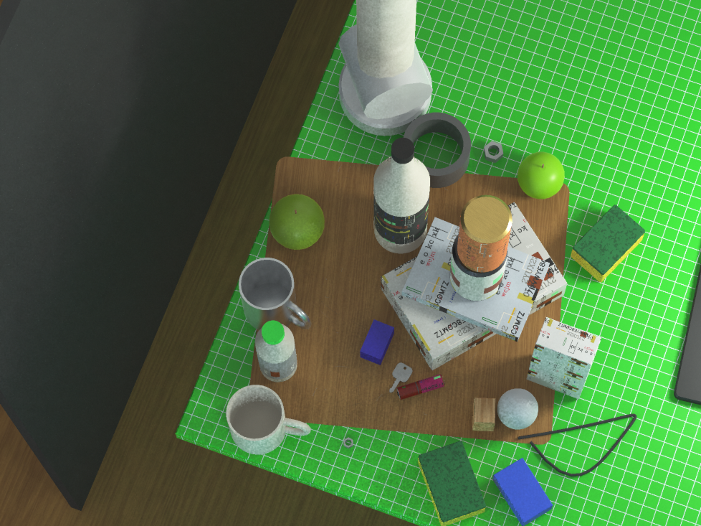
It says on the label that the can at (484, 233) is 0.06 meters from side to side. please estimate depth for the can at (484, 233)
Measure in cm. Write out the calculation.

Real size = 6.0 cm (your figure)
Endpoints: (458, 230), (509, 236)
Size in the image = √((509 − 458)² + (236 − 230)²) = 51 px
Focal length ≈ 2020 px
Distance from the camera = focal length × real size ÷ size in the image = 2020 × 6.0 ÷ 51 = 237.6 cm
